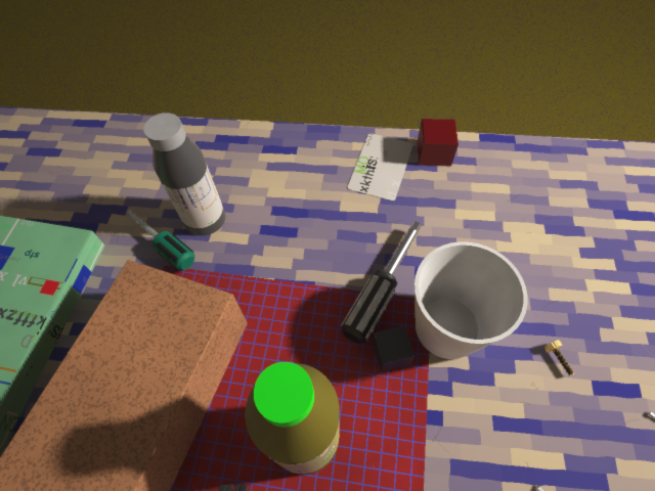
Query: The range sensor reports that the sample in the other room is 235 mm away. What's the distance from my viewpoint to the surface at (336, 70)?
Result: 1953 mm
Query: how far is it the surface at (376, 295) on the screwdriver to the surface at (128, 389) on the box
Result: 212 mm
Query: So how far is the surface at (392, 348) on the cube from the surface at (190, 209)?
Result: 225 mm
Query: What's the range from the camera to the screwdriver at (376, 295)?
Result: 410 mm
